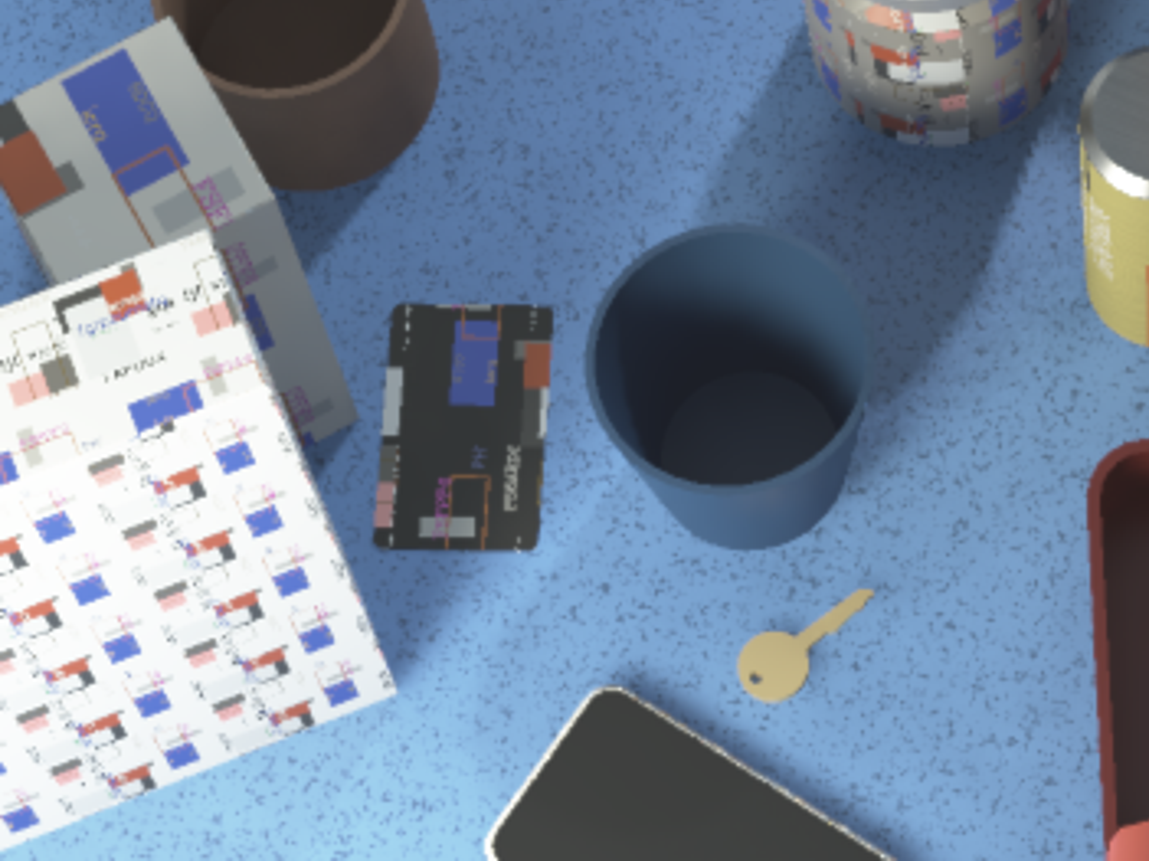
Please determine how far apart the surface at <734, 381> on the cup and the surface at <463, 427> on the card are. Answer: ~0.09 meters
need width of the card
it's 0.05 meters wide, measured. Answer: 0.05 meters
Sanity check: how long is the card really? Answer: ~0.08 meters
